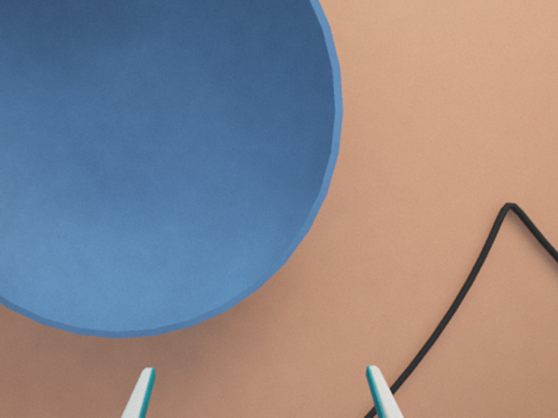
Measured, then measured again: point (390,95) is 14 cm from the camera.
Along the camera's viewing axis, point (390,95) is 14 cm out.
